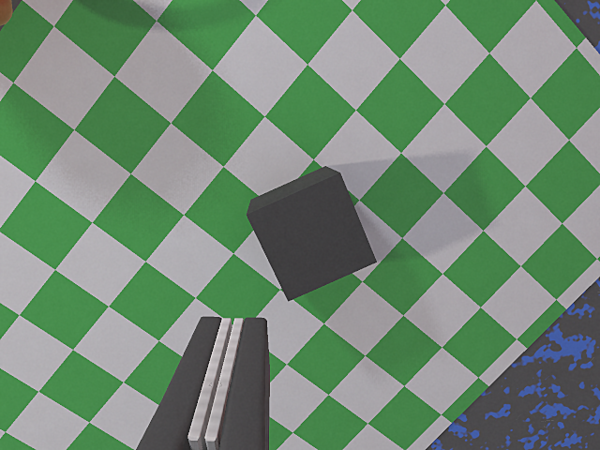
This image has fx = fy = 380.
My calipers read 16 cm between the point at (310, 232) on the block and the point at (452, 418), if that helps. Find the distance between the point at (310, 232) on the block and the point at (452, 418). 16 cm
